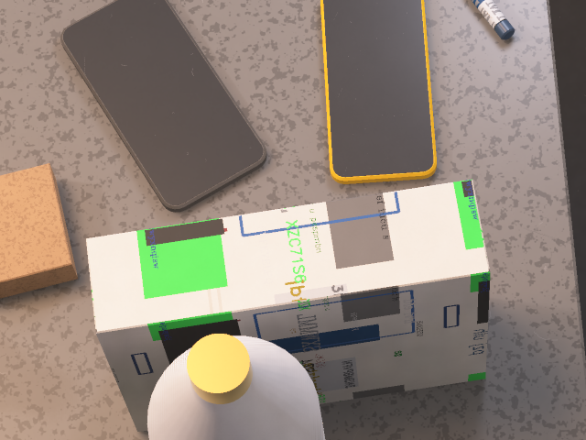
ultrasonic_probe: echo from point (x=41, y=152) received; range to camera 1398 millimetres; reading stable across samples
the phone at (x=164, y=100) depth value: 1398 millimetres
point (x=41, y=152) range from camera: 1398 millimetres
